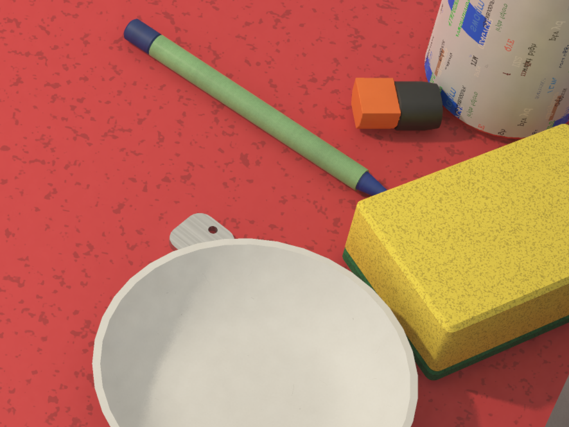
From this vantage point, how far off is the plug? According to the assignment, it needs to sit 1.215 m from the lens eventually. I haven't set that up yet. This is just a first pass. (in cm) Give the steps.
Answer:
Real size: about 4.0 cm
Edge pixels: (351, 104), (442, 104)
Apparent size = 442 - 351 = 91 px
Focal length: about 2090 px
Depth = focal length * real size / apparent size = 2090 * 4.0 / 91 = 91.9 cm
